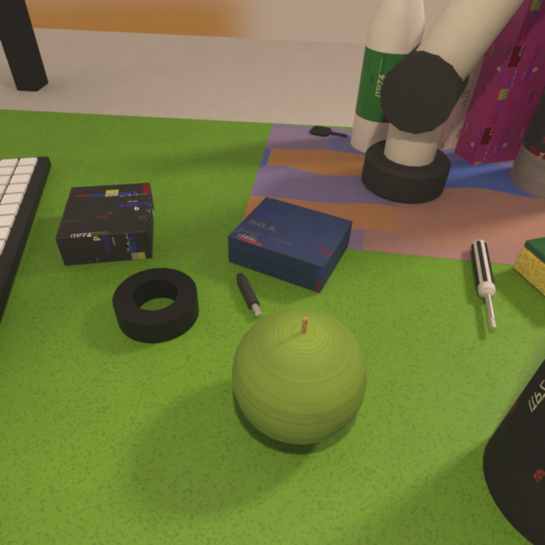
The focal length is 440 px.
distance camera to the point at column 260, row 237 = 0.36 m
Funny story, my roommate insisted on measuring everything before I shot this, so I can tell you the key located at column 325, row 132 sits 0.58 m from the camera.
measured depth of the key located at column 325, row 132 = 0.58 m
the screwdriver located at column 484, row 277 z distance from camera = 0.35 m
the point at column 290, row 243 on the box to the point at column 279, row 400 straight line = 0.16 m
